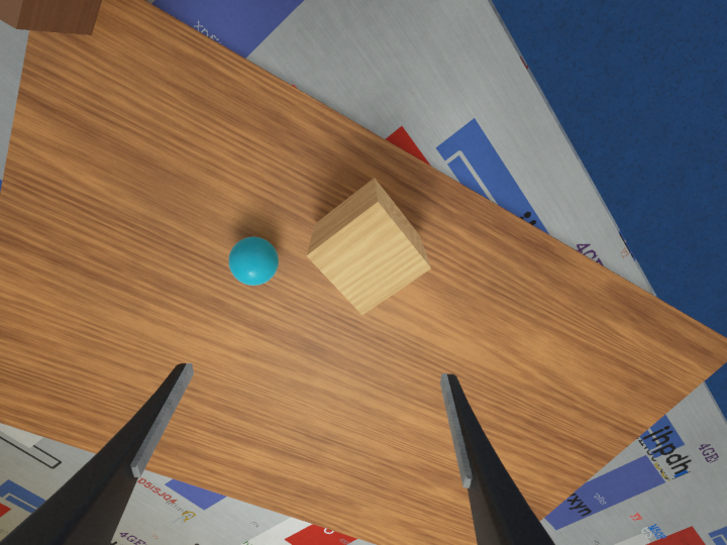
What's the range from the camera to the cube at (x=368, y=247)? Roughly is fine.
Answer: 0.21 m
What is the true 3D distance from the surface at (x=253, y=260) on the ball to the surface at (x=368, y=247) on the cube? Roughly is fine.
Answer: 0.07 m
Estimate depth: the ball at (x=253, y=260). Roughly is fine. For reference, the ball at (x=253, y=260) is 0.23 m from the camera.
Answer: 0.23 m
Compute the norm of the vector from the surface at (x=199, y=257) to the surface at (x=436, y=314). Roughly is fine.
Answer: 0.15 m
